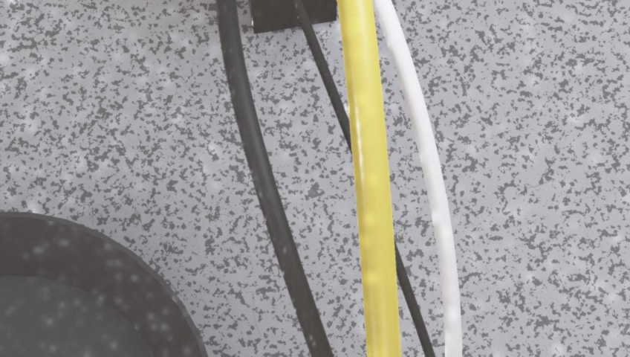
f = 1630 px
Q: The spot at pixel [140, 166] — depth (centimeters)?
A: Approx. 95.4 centimetres
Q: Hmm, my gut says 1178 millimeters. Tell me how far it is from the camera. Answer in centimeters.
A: Approx. 95.4 centimetres
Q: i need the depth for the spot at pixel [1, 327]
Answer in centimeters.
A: Approx. 92.2 centimetres
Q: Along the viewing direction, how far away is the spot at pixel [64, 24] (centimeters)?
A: Approx. 97.9 centimetres
